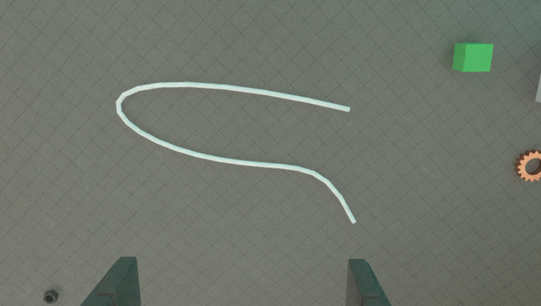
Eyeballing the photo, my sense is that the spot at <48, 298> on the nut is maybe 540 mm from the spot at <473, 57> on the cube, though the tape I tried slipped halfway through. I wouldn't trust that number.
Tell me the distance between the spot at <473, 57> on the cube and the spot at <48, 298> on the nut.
Roughly 487 mm
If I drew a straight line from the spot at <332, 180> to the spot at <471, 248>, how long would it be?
Roughly 164 mm
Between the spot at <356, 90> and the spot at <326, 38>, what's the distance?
Roughly 55 mm
